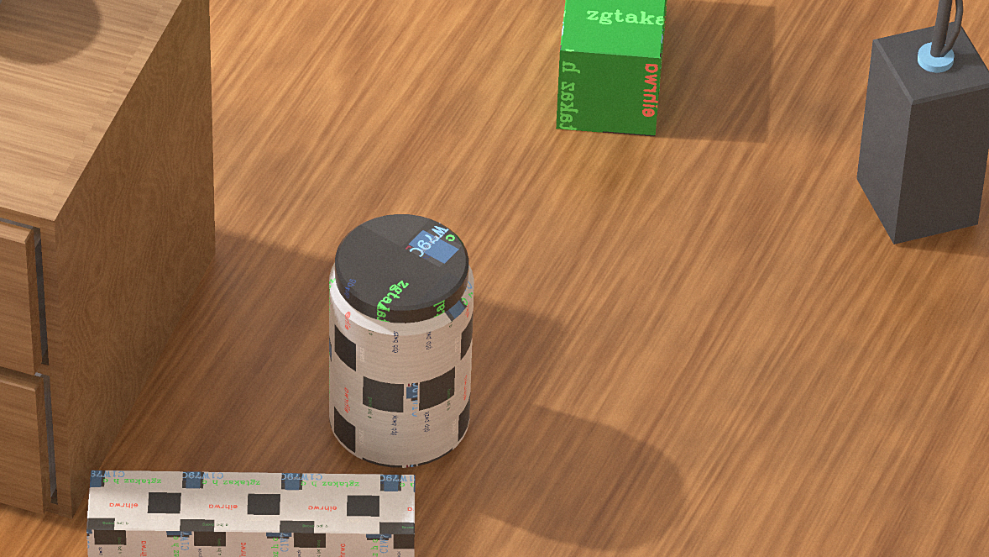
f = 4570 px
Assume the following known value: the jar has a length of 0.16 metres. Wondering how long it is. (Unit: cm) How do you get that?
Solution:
Real size ≈ 16.0 cm (your figure)
No estimate is needed, so the answer is 16.0 cm.
